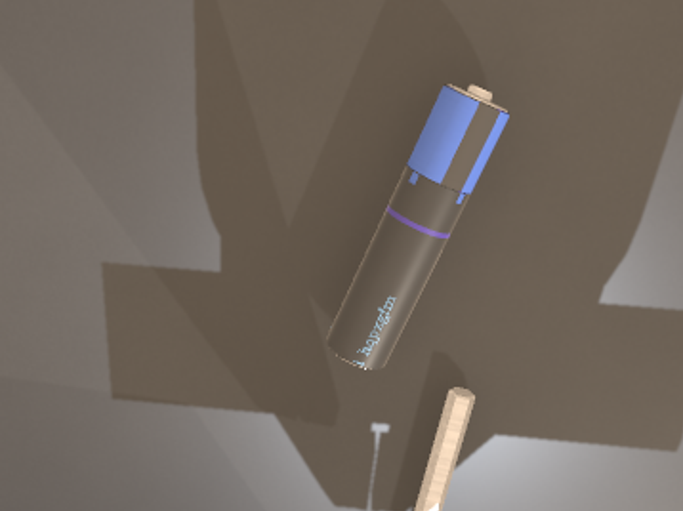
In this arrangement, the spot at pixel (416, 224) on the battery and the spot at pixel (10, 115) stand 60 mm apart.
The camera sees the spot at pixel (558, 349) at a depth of 116 mm.
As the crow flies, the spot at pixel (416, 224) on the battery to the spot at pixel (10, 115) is 60 mm.
